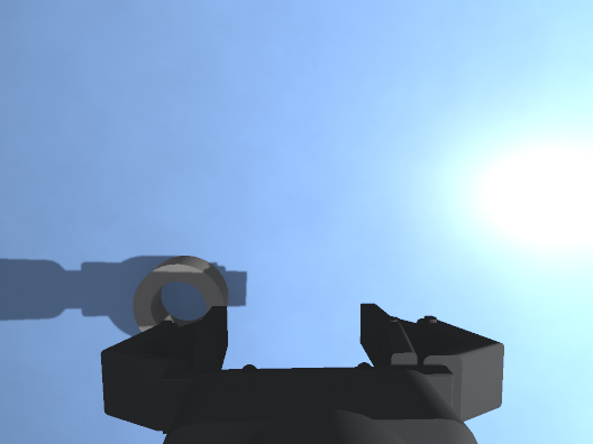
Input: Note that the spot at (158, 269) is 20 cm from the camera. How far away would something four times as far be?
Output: 80 cm.
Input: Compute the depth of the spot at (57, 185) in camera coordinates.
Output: ~20.7 cm.
